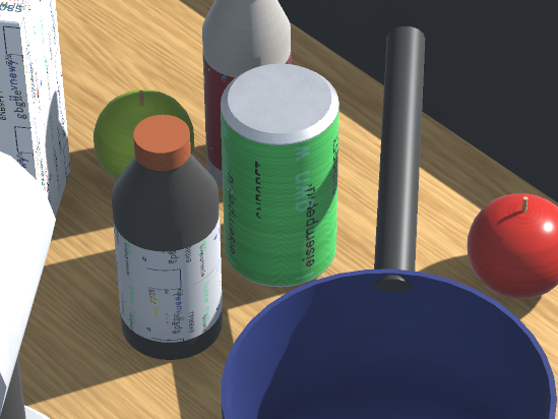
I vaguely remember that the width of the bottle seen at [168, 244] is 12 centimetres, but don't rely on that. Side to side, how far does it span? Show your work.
Distance ~ 127.5 cm
Edge pixels: (115, 239), (220, 235)
Span in the image = sqrt((220 - 115)**2 + (239 - 235)**2) = 105 px
Focal length ~ 2340 px
True span = distance * span in the image / focal length = 127.5 * 105 / 2340 = 5.7 cm
